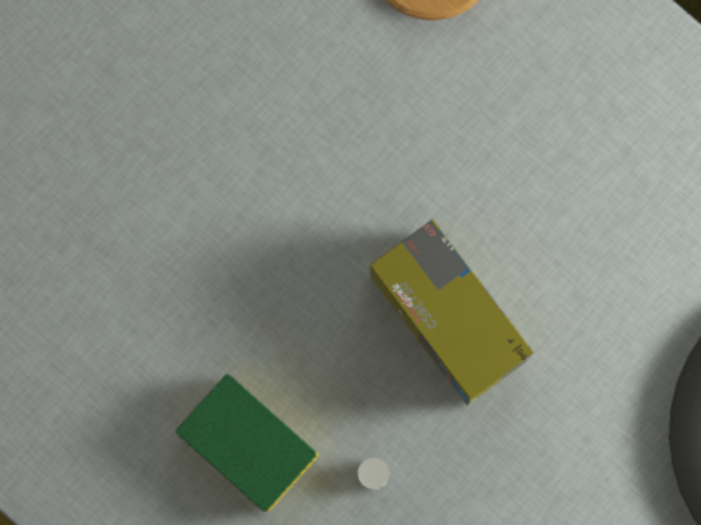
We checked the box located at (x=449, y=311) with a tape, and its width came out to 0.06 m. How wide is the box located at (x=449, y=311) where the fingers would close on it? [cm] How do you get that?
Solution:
Actual size = 6.0 cm (given)
There's nothing to calculate: the width is 6.0 cm.
